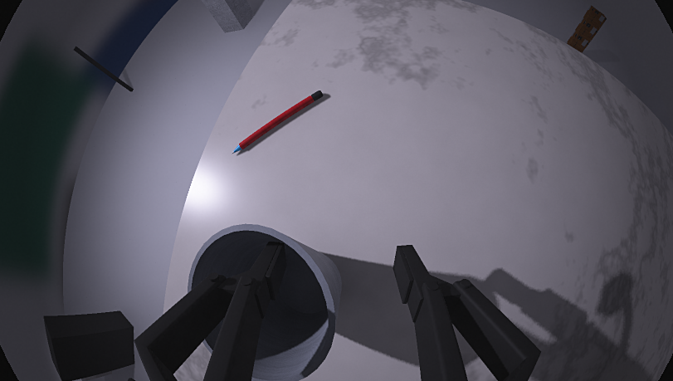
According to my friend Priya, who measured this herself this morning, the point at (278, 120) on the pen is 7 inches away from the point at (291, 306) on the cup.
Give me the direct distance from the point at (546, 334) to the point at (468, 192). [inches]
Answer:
7
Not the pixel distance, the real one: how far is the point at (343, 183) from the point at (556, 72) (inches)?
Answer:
13.4
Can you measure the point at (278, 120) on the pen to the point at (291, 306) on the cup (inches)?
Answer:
7
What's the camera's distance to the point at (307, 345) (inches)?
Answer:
4.5
